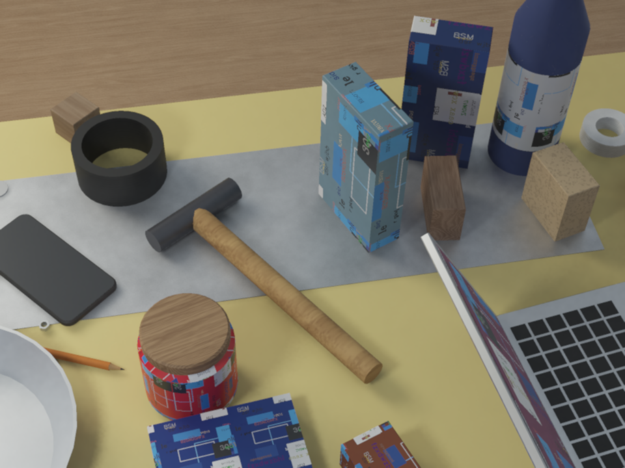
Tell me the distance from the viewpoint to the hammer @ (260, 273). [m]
1.074 meters

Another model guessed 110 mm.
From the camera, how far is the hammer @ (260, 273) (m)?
1.074 meters

